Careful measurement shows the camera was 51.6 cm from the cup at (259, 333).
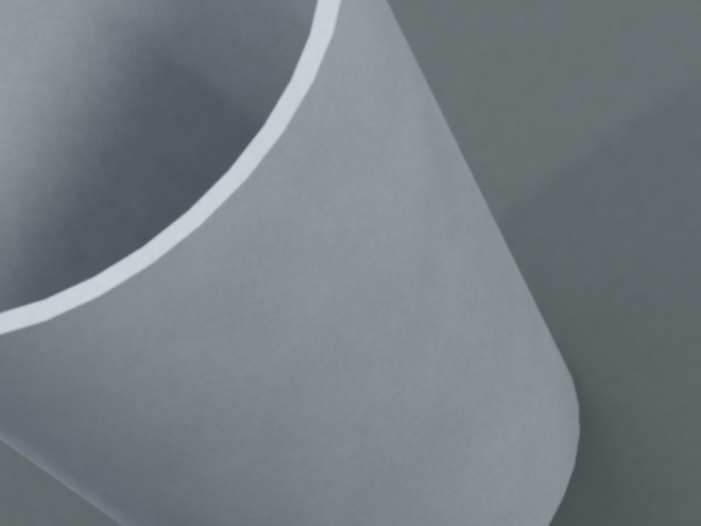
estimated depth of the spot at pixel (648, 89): 64.5 cm
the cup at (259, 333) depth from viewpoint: 51.6 cm
